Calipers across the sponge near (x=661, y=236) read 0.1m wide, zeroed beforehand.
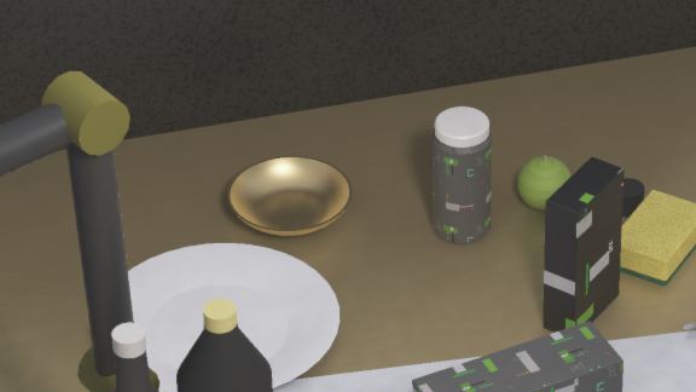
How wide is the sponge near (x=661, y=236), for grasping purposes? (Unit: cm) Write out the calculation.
Real span = 10.0 cm (from the question)
Answer: 10.0 cm
